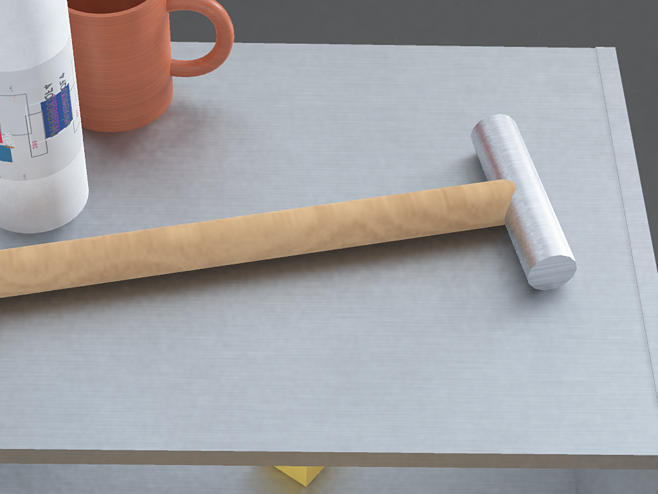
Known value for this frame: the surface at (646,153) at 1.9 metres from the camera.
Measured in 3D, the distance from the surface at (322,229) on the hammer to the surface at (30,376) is 0.127 metres.
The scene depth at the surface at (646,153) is 1.9 metres.
